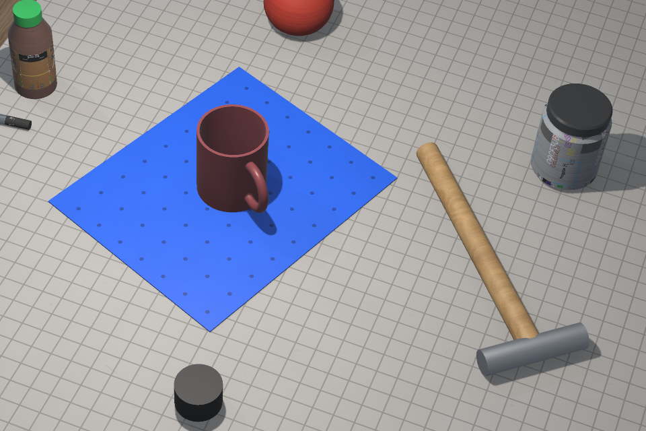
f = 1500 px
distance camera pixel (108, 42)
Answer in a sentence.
The depth of pixel (108, 42) is 1.73 m.
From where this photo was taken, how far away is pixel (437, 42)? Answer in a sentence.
Pixel (437, 42) sits 1.77 m from the camera.
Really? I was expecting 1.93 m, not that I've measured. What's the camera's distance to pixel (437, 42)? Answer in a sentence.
The depth at pixel (437, 42) is 1.77 m.
